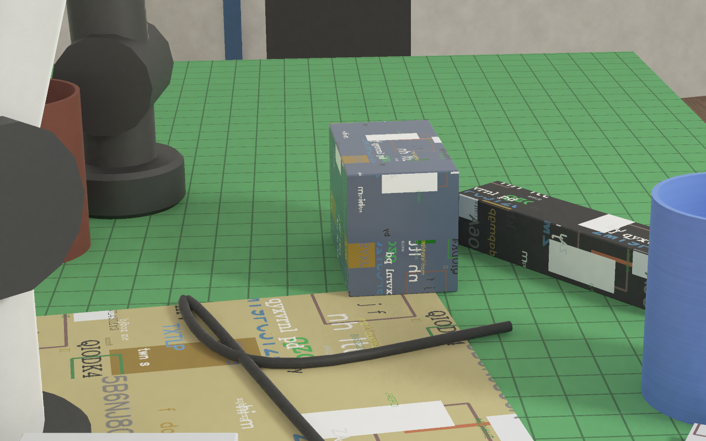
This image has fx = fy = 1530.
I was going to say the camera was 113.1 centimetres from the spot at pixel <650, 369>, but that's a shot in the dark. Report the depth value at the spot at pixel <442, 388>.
84.6 centimetres
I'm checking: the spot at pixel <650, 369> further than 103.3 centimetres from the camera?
No
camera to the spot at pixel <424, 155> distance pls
98.8 centimetres
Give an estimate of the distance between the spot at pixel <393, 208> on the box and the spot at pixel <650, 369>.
21.2 centimetres
